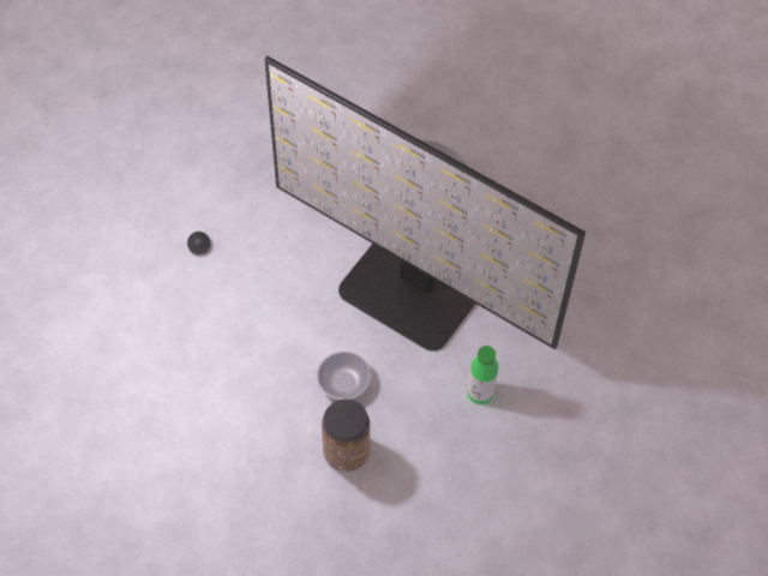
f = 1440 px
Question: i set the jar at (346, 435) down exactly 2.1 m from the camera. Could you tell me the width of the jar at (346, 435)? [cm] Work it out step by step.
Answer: Depth = 210.0 cm (as stated)
Opposite edges: (322, 435), (370, 435)
Size in the image = 370 − 322 = 48 px
Actual size = depth × size in the image ÷ focal length = 210.0 × 48 ÷ 1440 = 7.0 cm
